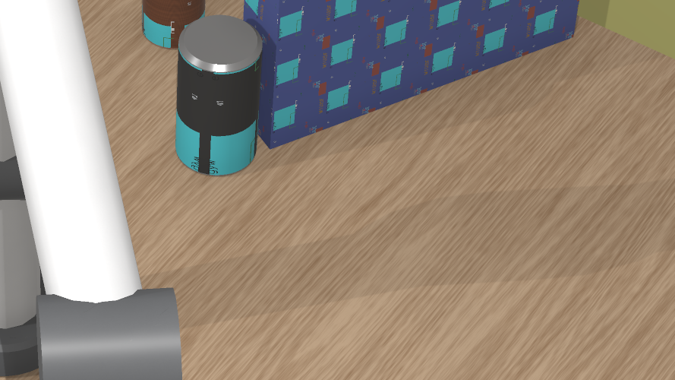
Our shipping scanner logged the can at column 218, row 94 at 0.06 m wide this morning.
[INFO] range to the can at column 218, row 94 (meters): 2.06
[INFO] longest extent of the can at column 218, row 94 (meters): 0.12
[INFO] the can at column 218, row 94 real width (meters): 0.06
